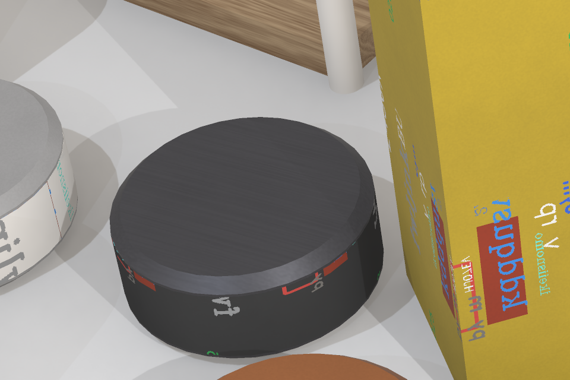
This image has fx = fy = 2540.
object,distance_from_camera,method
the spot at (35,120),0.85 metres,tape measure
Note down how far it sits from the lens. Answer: That's 0.85 metres.
